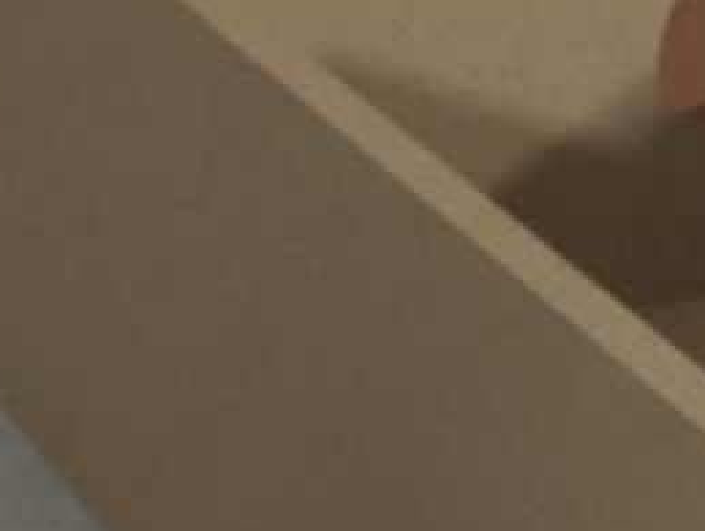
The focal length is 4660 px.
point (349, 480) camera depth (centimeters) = 73.5
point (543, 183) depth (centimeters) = 97.4
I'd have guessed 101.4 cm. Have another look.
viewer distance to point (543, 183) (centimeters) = 97.4
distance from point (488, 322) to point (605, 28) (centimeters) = 31.1
